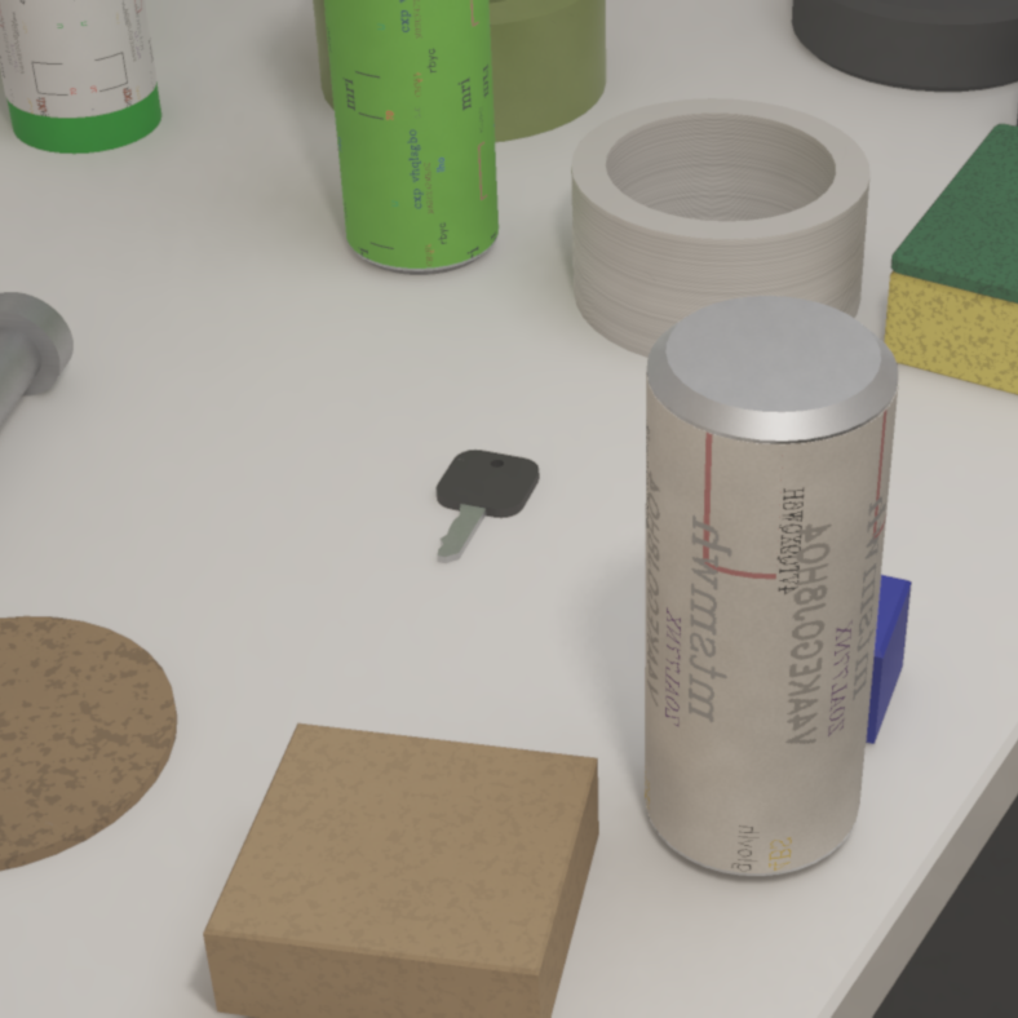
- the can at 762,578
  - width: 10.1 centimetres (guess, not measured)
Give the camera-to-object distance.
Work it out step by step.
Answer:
Physical size ≈ 5.1 cm
Edges: (646, 585), (879, 586)
Size in the image = √((879 - 646)² + (586 - 585)²) = 233 px
Focal length ≈ 2070 px
Distance = focal length × physical size / size in the image = 2070 × 5.1 / 233 = 45.3 cm
